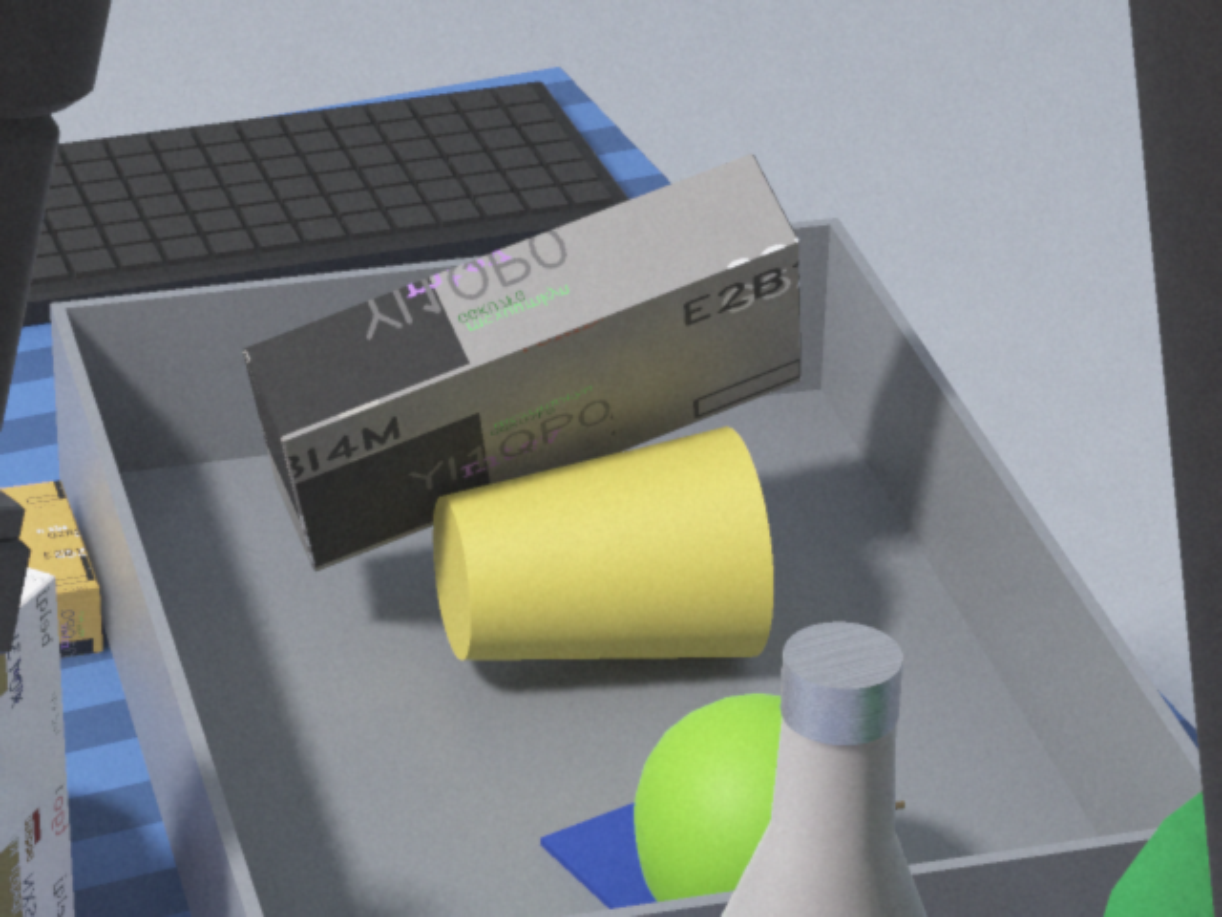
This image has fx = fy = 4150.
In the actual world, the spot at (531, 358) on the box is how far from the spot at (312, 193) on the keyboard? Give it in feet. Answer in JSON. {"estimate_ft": 1.2}
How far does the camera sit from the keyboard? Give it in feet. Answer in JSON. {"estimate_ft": 5.6}
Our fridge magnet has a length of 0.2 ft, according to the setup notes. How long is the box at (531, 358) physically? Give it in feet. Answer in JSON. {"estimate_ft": 0.6}
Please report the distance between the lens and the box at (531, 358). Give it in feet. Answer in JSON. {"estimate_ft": 4.5}
